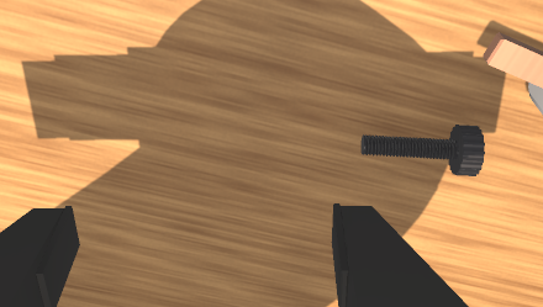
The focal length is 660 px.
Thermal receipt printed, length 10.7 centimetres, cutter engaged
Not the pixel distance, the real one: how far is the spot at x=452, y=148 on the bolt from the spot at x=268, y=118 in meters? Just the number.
0.044
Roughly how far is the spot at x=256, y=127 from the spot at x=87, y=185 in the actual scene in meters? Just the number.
0.046
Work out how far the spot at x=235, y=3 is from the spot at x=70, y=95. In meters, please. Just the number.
0.045
